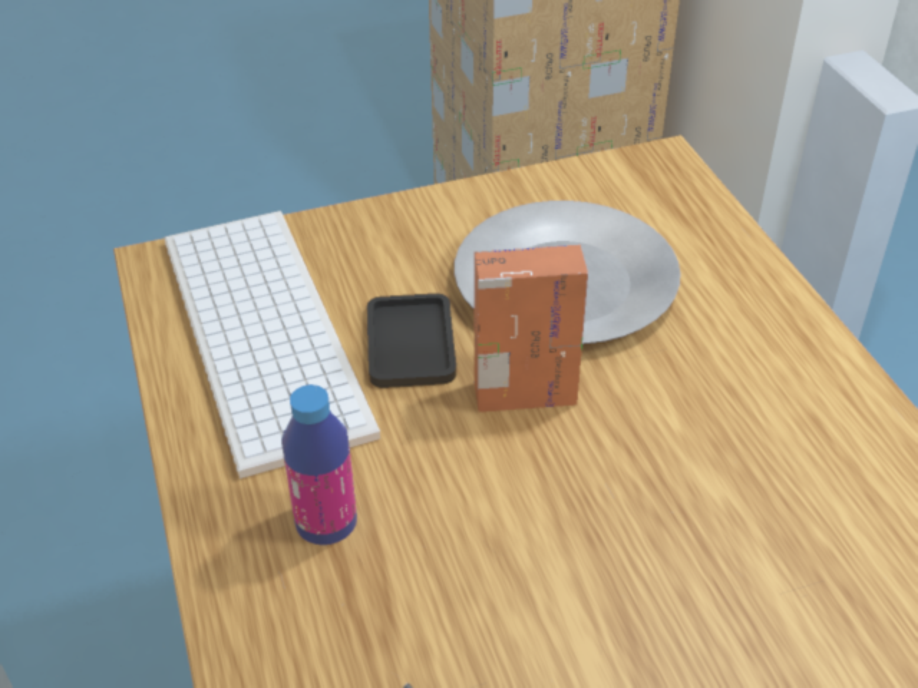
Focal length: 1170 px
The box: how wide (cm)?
9.6 cm
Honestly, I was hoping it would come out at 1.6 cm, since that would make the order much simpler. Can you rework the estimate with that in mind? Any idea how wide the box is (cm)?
9.6 cm
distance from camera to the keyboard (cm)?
114 cm
